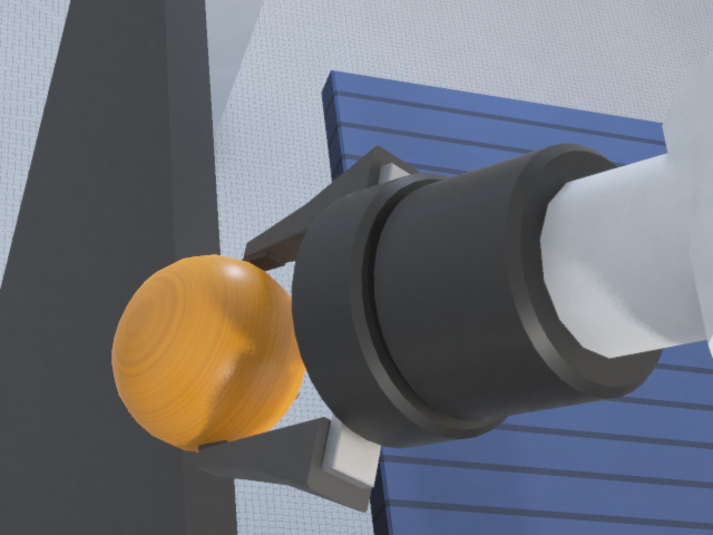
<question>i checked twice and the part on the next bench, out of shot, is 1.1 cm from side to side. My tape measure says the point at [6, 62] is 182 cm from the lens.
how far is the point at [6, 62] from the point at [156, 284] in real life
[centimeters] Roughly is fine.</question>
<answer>Roughly 141 cm</answer>
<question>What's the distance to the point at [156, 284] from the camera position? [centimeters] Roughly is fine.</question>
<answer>Roughly 48 cm</answer>
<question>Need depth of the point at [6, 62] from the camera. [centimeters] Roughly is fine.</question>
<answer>182 cm</answer>
